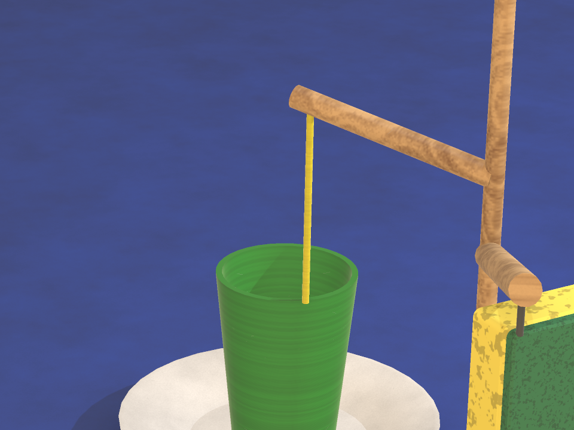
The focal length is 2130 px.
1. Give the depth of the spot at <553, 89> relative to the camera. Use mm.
1864 mm from the camera.
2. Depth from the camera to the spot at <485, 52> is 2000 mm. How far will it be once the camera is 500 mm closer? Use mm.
That would be 1500 mm.
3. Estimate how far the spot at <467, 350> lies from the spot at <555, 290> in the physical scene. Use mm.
Straight line: 543 mm.
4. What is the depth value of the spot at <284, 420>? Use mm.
Depth: 1041 mm.
